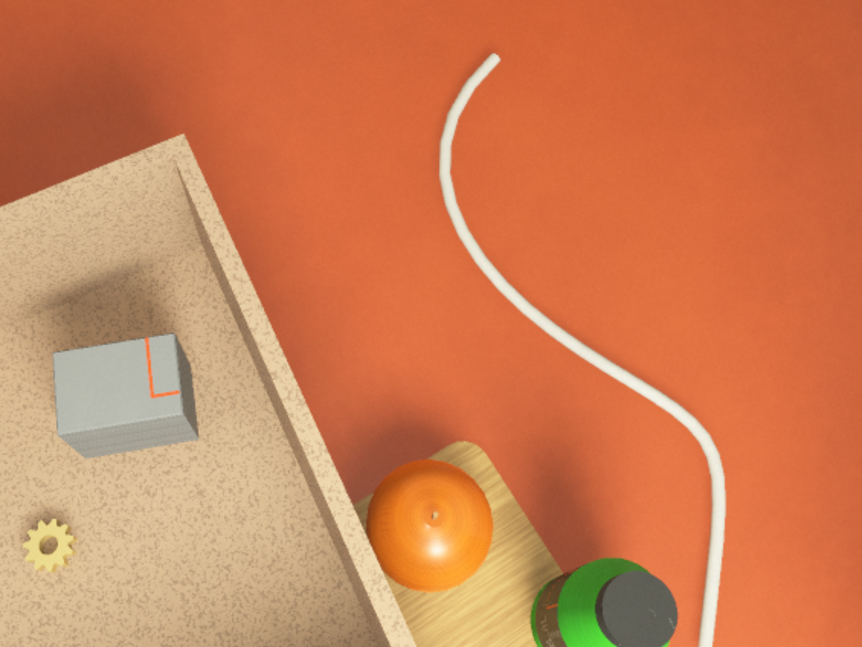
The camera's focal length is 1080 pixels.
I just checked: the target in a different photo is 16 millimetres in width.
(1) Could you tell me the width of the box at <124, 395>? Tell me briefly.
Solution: The physical width of the box at <124, 395> comes out to 66 millimetres.
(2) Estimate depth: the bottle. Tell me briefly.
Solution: The range from the camera to the bottle is 425 millimetres.
